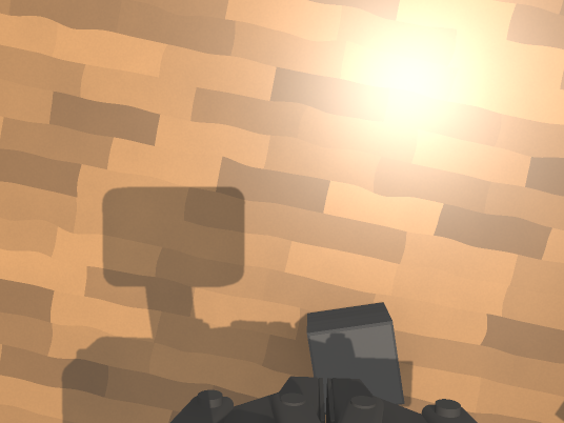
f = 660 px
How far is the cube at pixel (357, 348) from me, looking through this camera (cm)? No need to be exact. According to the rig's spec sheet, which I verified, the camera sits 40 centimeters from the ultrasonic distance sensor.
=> 21
